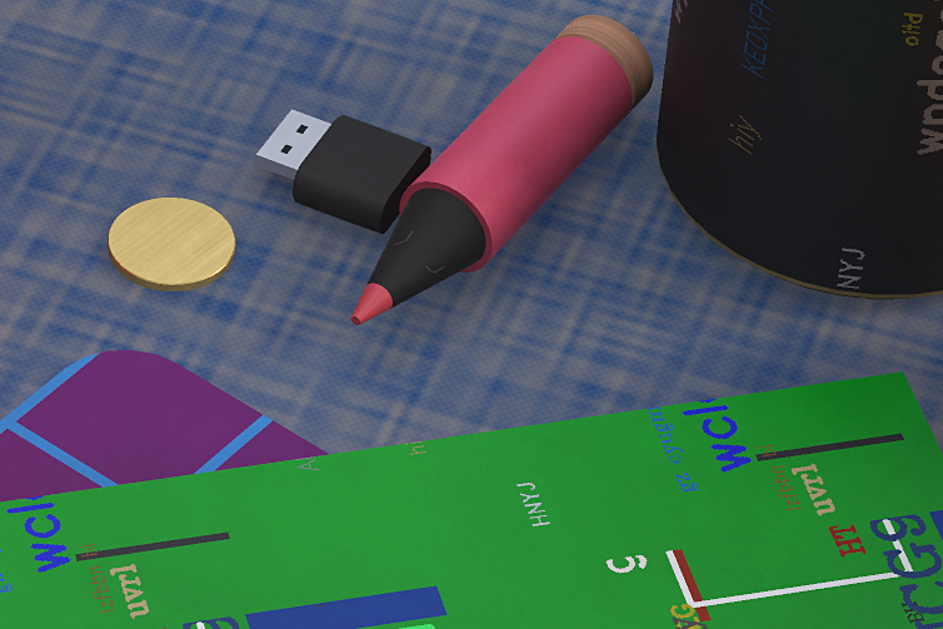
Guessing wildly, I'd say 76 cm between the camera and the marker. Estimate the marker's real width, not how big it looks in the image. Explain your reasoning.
Depth ≈ 87.3 cm
Edges: (454, 141), (531, 215)
Apparent size = √((531 - 454)² + (215 - 141)²) = 107 px
Focal length ≈ 5000 px
True size = depth · apparent size / focal length = 87.3 · 107 / 5000 = 1.9 cm
